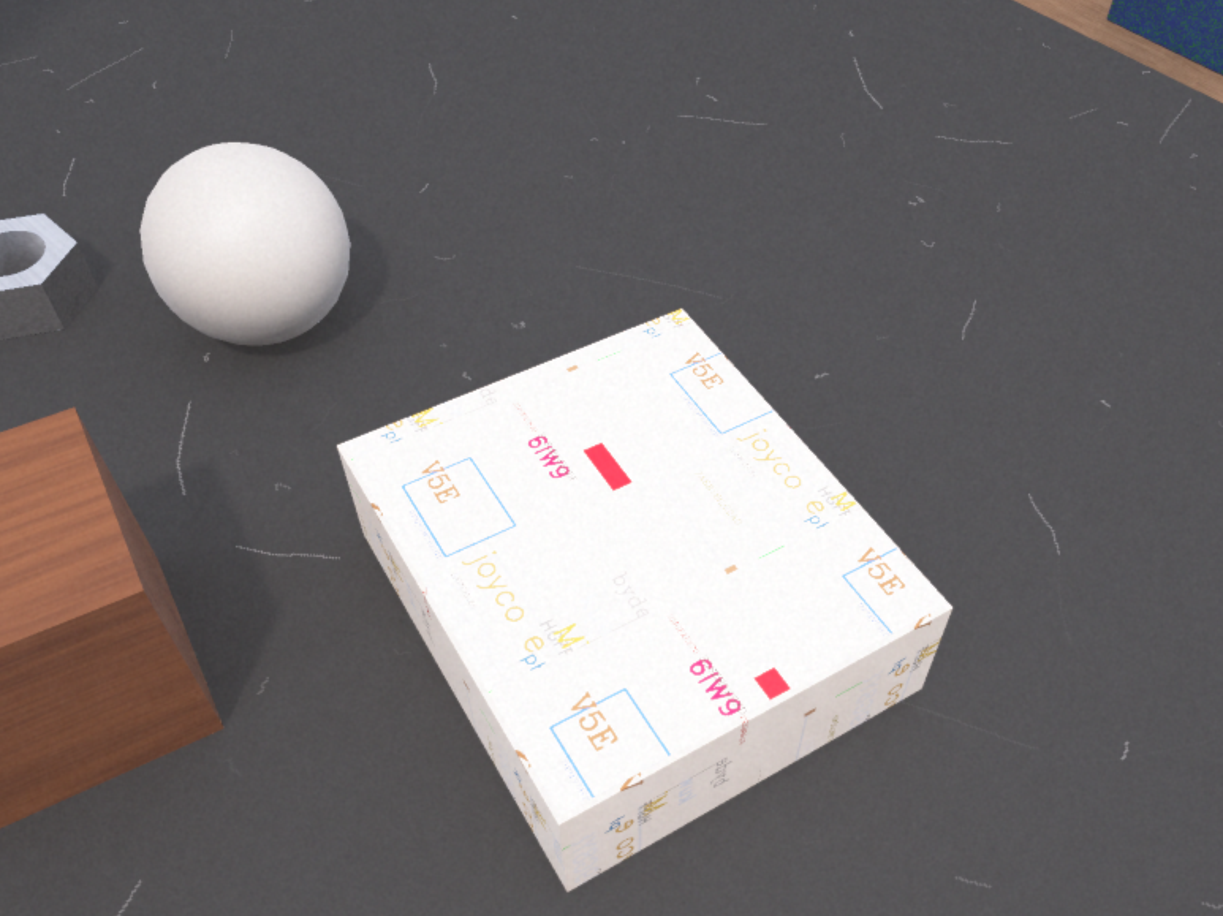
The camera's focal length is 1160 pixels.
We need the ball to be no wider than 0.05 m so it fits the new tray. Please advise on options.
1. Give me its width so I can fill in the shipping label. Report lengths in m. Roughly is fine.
0.04 m
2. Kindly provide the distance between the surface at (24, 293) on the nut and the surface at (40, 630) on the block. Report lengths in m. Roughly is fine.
0.12 m
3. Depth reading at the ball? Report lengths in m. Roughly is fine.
0.23 m
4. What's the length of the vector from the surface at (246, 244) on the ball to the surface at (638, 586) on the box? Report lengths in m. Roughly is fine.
0.11 m
